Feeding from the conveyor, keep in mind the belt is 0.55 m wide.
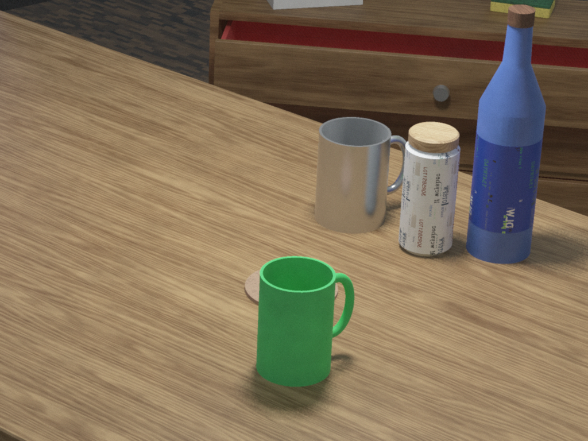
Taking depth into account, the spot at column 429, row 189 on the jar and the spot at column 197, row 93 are 0.55 m apart.
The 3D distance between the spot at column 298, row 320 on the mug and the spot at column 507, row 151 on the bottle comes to 0.38 m.
